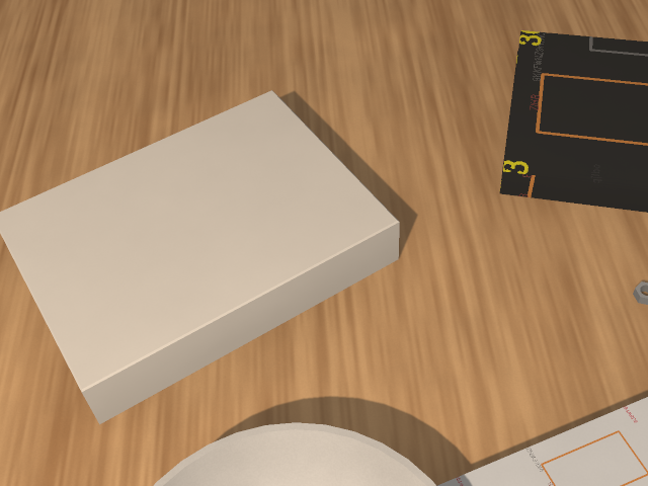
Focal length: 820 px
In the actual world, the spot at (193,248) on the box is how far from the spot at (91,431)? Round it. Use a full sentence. Going straight from the spot at (193,248) on the box to the spot at (91,431) covers 0.1 meters.
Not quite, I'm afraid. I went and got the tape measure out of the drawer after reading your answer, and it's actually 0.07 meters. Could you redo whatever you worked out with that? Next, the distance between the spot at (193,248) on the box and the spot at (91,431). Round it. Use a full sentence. Taking depth into account, the spot at (193,248) on the box and the spot at (91,431) are 0.07 meters apart.
